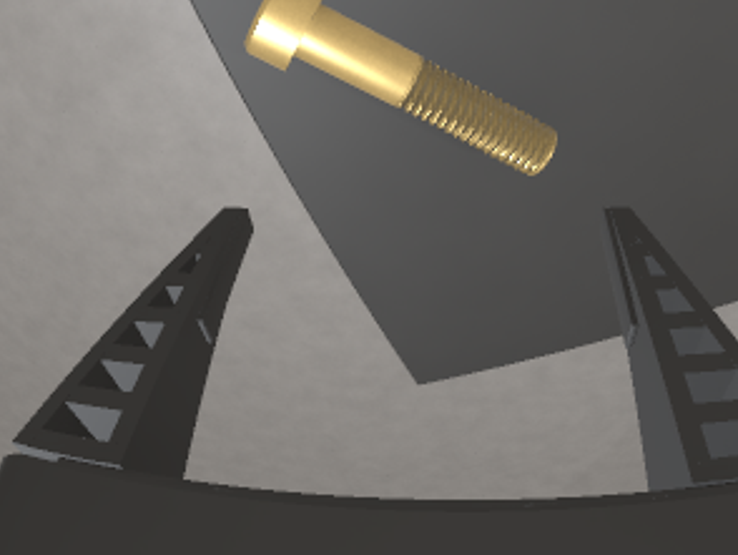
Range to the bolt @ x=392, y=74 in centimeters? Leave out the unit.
18.9

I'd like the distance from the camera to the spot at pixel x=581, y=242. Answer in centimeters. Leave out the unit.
26

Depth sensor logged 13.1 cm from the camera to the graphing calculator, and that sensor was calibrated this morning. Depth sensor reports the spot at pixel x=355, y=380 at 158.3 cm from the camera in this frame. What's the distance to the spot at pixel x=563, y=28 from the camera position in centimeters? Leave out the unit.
21

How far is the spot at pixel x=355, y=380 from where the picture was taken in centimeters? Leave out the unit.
158.3

